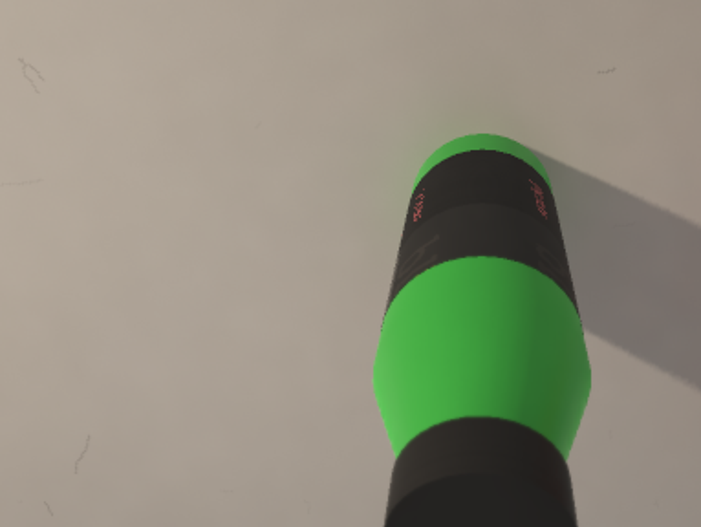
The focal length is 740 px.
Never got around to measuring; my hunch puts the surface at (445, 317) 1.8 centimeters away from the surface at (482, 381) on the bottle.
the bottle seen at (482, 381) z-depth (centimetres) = 12.1
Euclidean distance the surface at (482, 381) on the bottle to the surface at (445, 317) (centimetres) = 1.7
